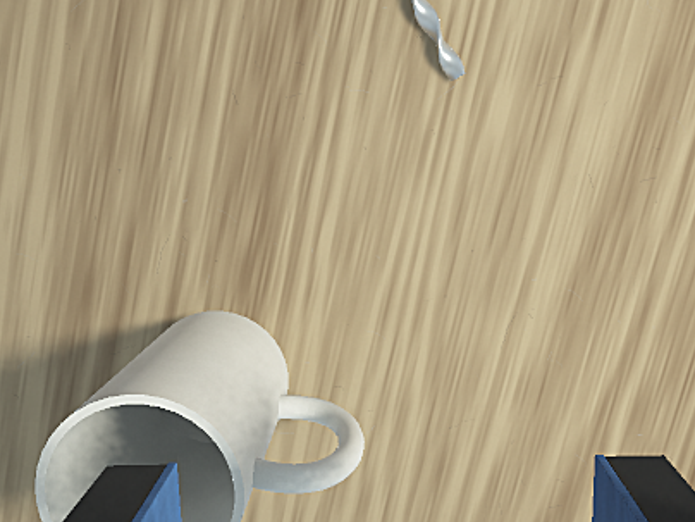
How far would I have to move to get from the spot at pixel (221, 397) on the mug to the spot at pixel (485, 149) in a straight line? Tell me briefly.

6.2 inches

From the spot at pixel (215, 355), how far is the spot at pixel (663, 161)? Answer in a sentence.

It comes to 8.2 inches.

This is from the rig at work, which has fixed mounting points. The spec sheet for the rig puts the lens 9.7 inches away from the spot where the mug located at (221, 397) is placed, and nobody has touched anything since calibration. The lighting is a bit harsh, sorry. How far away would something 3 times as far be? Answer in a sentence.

That comes to 29.1 inches.

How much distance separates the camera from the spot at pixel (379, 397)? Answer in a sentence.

The camera is 13.3 inches from the spot at pixel (379, 397).

